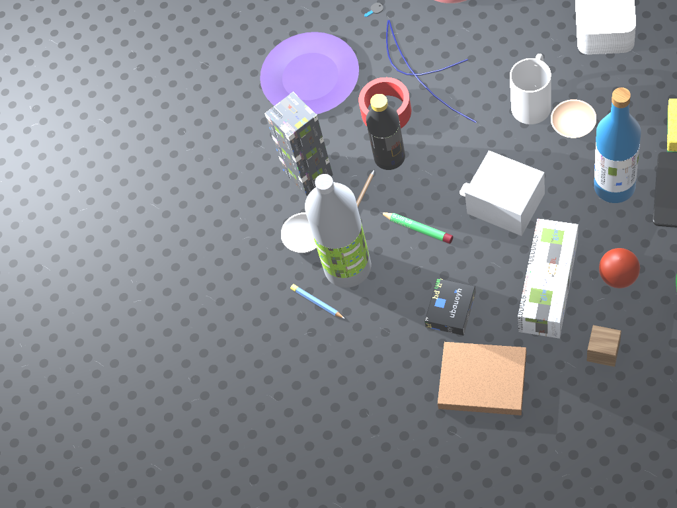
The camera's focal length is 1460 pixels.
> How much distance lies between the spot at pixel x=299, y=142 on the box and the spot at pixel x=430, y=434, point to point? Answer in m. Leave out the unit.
0.57
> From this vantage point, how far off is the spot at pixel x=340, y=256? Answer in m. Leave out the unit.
2.56
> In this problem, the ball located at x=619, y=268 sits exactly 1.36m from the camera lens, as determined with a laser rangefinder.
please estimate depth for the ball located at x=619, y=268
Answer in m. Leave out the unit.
1.36
